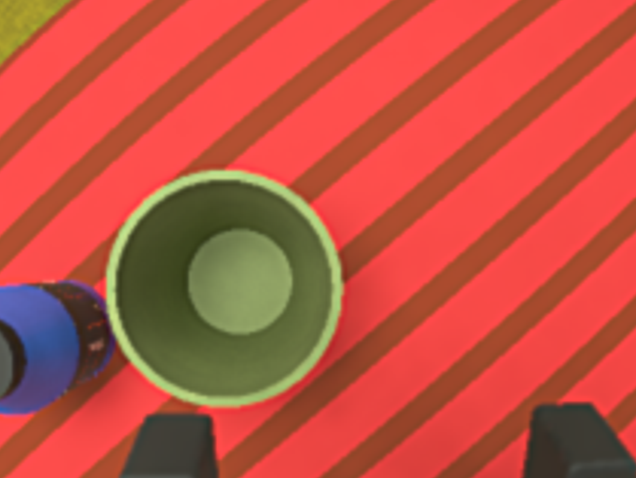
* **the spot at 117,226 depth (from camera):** 12.2 inches.
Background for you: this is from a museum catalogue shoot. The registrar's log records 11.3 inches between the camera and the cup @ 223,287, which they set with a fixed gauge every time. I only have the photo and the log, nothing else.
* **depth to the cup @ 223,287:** 11.3 inches.
